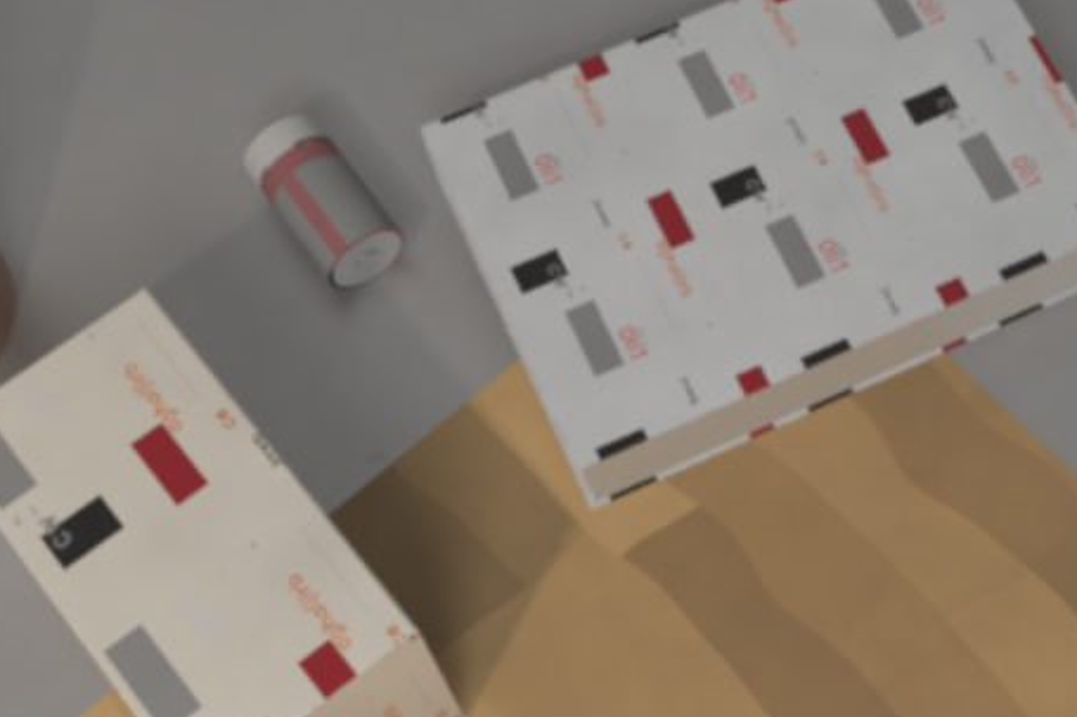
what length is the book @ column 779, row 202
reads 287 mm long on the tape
The span of the book @ column 779, row 202 along its longest direction is 287 mm.

